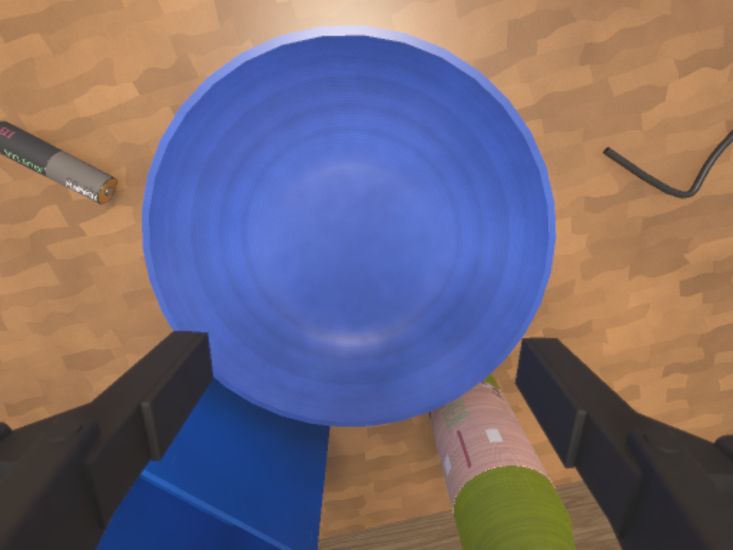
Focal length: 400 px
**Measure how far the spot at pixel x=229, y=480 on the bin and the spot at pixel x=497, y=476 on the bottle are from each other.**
110 mm

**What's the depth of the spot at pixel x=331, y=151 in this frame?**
188 mm

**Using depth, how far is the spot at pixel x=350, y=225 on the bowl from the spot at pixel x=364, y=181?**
23 mm

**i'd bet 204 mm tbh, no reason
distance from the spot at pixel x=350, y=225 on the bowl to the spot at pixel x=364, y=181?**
23 mm

